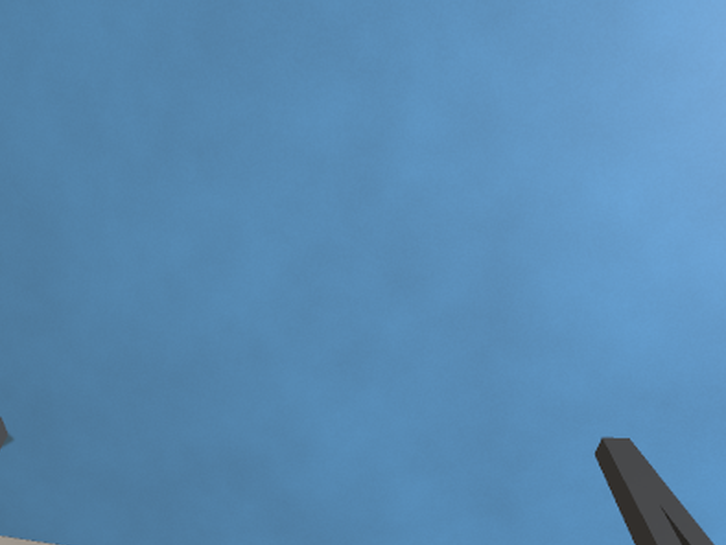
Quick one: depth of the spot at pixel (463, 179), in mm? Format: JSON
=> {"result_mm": 186}
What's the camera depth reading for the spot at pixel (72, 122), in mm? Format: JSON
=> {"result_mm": 185}
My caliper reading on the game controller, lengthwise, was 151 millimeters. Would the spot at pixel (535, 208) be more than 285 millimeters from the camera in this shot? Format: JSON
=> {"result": false}
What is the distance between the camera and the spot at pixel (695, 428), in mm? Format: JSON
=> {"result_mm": 200}
